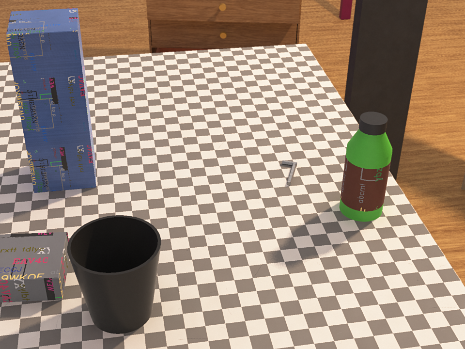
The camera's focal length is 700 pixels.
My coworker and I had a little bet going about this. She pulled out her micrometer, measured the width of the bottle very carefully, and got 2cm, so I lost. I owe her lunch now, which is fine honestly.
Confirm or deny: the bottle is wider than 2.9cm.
No.
